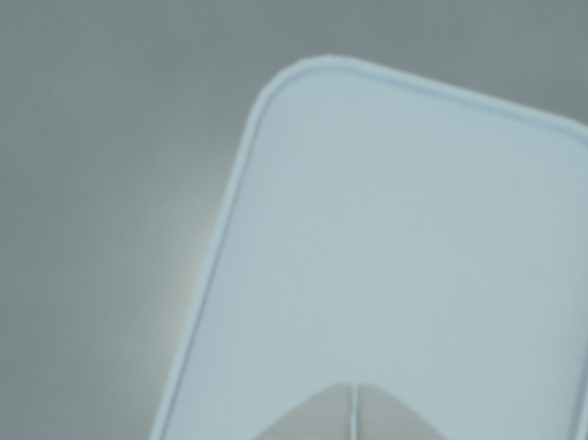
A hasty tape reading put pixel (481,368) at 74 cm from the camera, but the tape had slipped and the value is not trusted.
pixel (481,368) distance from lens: 27.6 cm
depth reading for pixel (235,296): 28.1 cm
